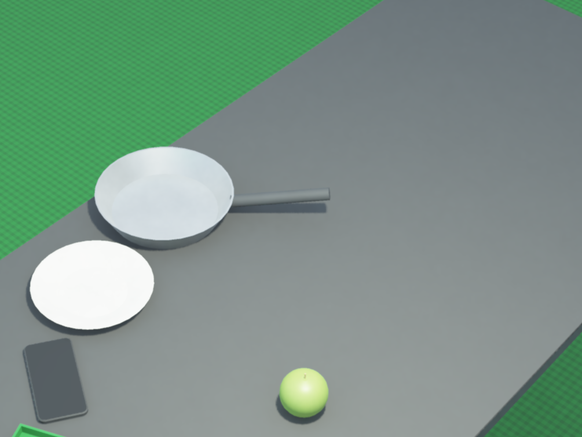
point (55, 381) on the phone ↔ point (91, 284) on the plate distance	0.2 m
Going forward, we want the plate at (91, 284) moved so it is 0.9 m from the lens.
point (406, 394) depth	2 m
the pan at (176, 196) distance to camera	2.3 m
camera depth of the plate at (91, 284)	2.2 m
